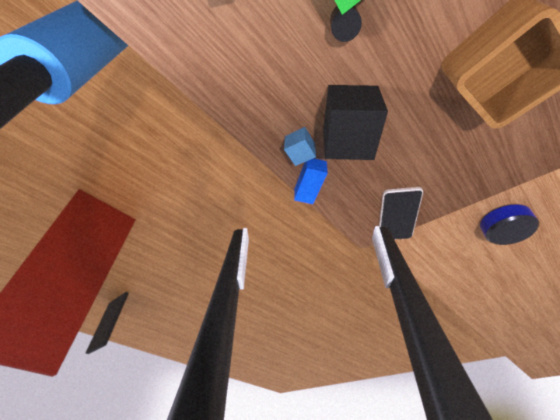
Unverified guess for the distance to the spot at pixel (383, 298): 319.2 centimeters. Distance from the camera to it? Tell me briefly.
271.5 centimeters or so.
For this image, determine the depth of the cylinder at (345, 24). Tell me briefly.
The cylinder at (345, 24) sits about 32.8 centimeters away.
